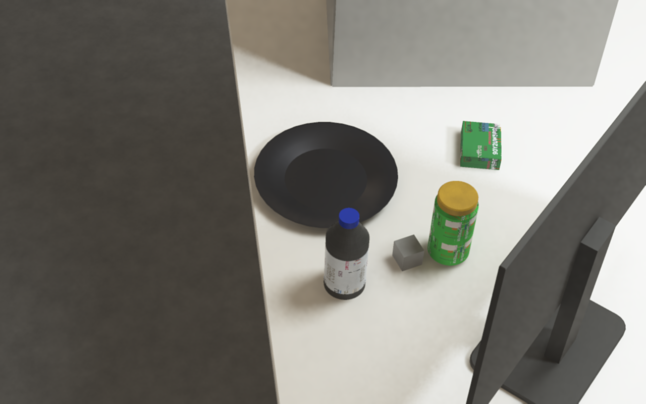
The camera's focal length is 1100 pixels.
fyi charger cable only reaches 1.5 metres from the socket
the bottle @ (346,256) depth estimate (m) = 1.6
